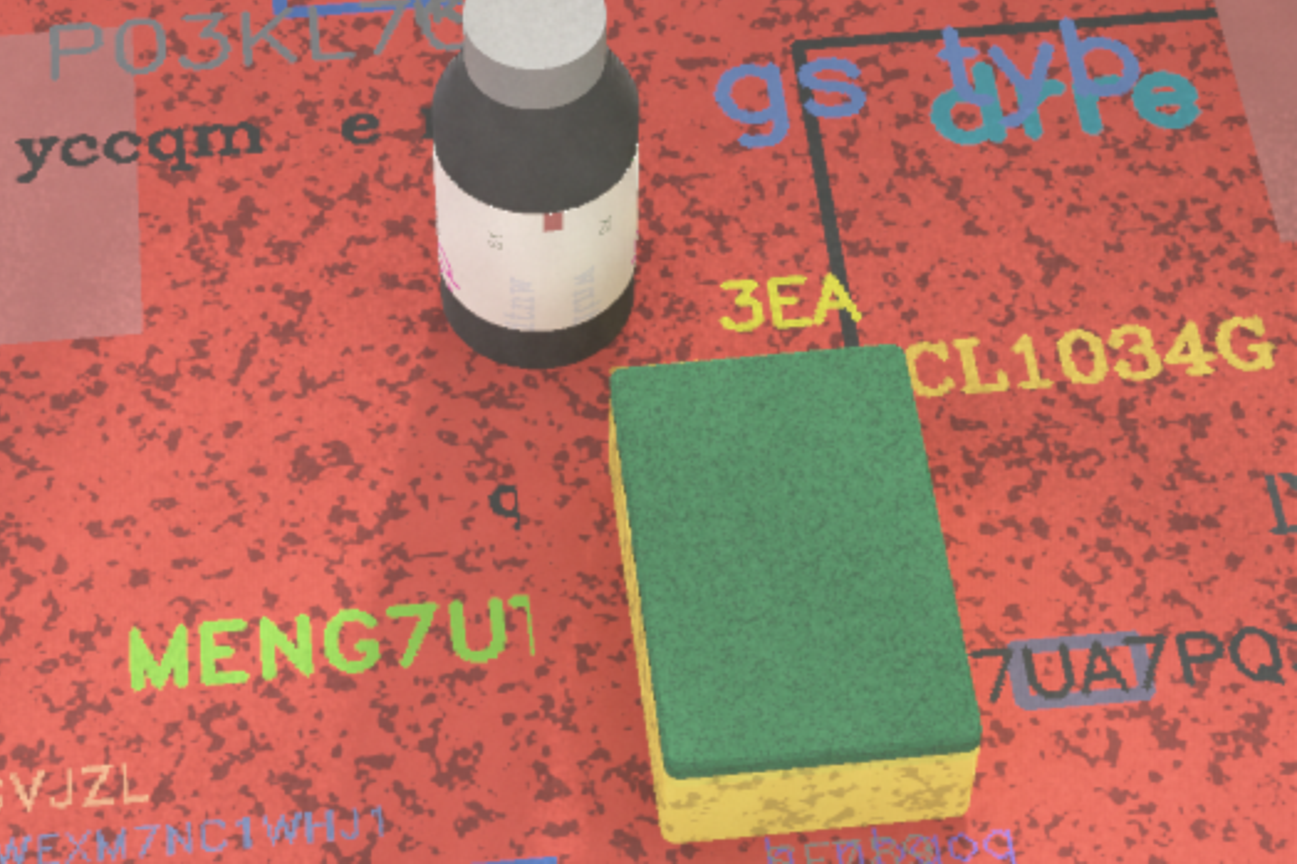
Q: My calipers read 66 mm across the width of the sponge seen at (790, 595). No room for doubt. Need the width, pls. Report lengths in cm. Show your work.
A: Real size = 6.6 cm (from the question)
Answer: 6.6 cm
